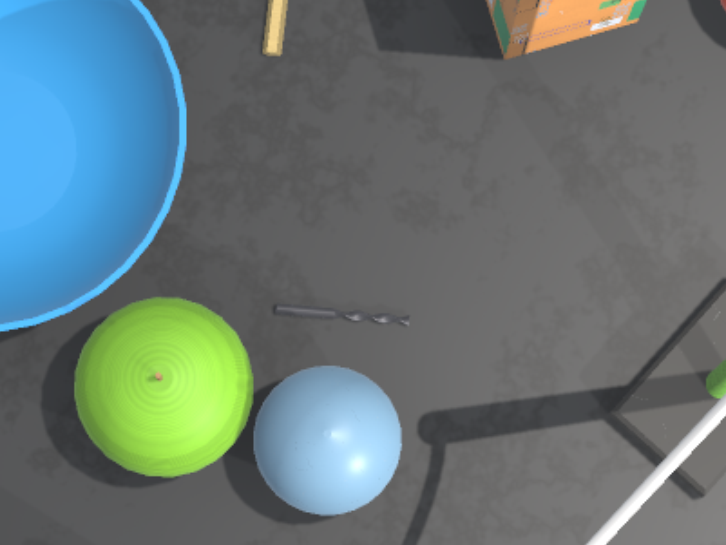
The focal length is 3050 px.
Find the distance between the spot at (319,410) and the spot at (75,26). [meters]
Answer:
About 0.21 metres.
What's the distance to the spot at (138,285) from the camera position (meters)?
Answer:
About 1.33 metres.
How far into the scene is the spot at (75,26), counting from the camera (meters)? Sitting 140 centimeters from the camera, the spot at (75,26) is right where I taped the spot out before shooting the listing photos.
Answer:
1.4 metres.
